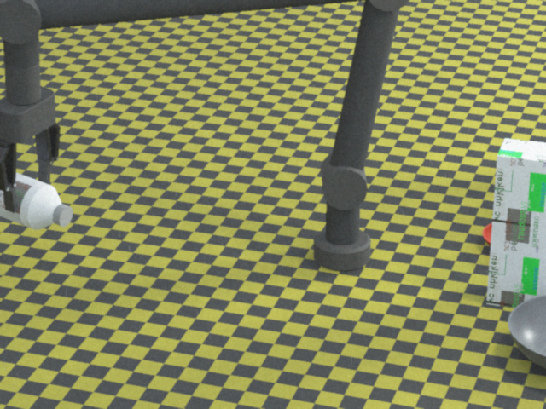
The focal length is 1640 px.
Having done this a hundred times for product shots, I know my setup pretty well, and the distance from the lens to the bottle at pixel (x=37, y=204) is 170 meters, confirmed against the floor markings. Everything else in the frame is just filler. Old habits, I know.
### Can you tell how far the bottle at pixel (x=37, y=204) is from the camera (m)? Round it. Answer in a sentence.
About 2.3 meters, going by the photo. Is 170 meters a typo?

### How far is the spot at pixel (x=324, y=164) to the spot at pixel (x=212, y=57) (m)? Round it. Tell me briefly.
About 0.8 meters.

